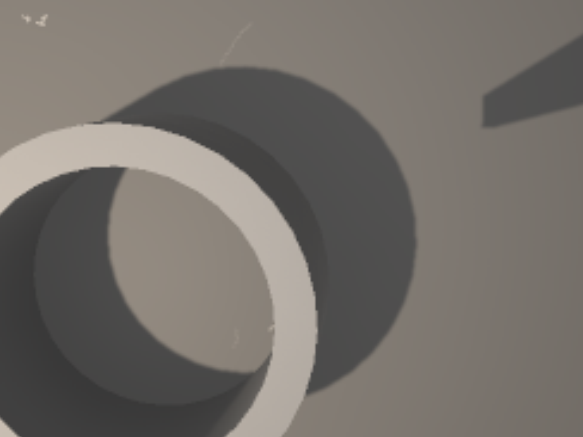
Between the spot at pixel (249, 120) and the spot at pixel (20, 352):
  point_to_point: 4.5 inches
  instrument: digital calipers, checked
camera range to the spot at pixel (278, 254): 11.3 inches
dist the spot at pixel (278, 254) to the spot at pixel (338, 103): 3 inches
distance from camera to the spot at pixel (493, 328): 13.7 inches
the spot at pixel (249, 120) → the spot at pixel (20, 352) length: 4.5 inches
